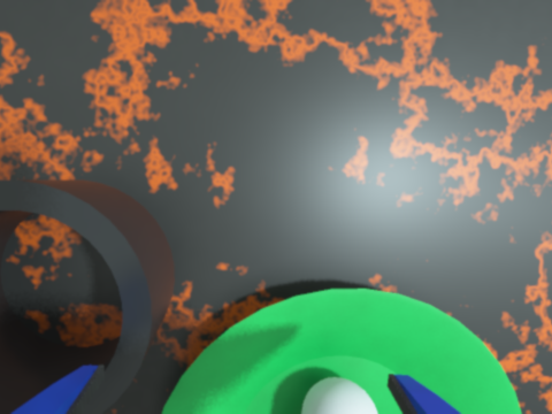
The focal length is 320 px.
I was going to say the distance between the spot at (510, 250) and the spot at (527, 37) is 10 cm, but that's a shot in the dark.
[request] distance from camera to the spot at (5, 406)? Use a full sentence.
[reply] Relative to the camera, the spot at (5, 406) sits at a depth of 11.2 cm.
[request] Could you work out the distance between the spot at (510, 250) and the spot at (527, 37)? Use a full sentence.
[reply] The straight-line distance between the spot at (510, 250) and the spot at (527, 37) is 11.1 cm.
